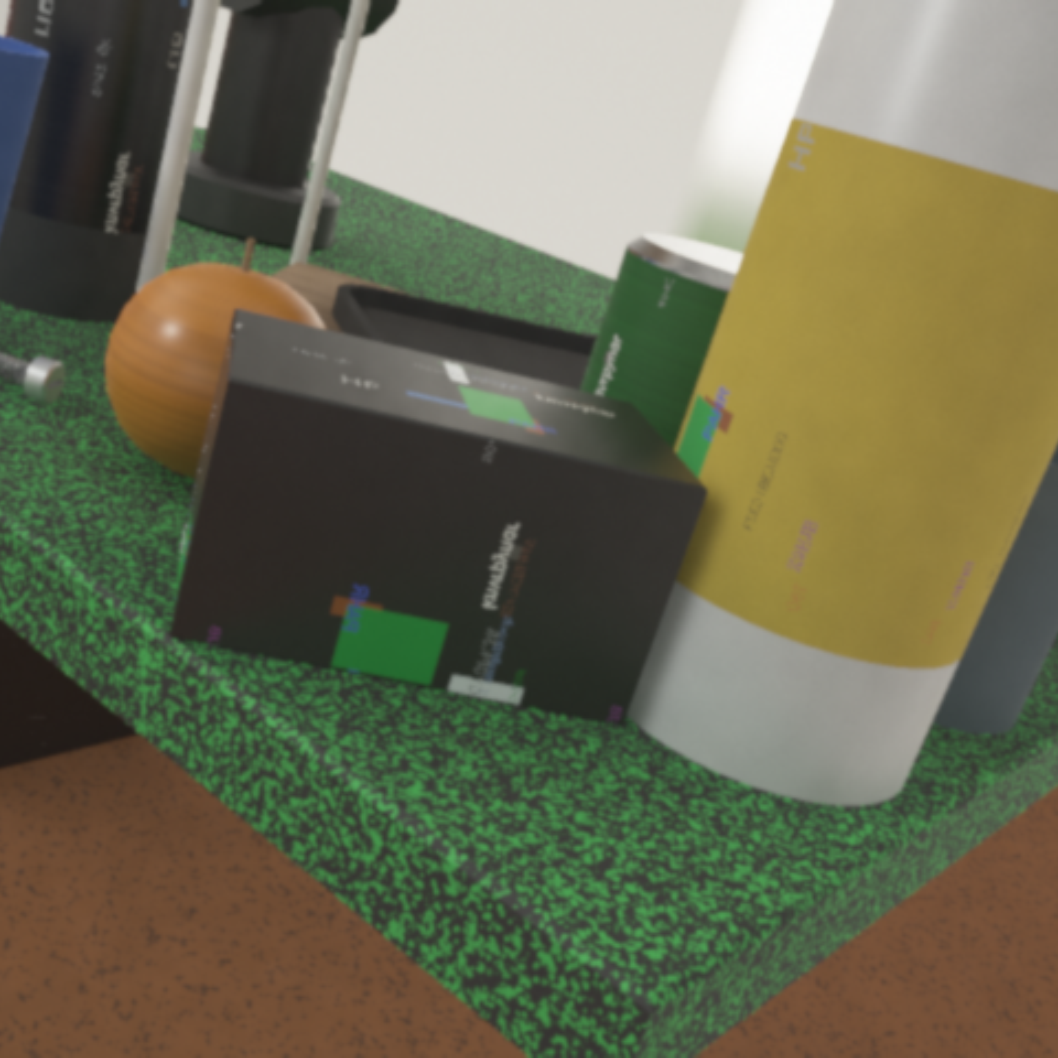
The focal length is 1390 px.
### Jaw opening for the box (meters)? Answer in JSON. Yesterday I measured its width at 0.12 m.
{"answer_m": 0.12}

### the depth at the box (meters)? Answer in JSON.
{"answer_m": 0.33}

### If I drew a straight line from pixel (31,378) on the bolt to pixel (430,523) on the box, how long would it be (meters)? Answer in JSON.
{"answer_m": 0.2}

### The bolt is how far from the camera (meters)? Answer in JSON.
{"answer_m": 0.47}

